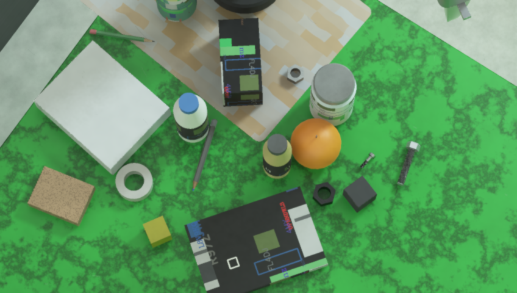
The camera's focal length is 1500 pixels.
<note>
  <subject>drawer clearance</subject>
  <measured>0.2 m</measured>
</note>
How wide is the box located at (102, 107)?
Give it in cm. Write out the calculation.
Distance from the camera ≈ 234.6 cm
Edges: (62, 71), (142, 143)
Size in pixels = √((142 − 62)² + (143 − 71)²) = 108 px
True size = distance from the camera × size in pixels / focal length = 234.6 × 108 / 1500 = 16.9 cm
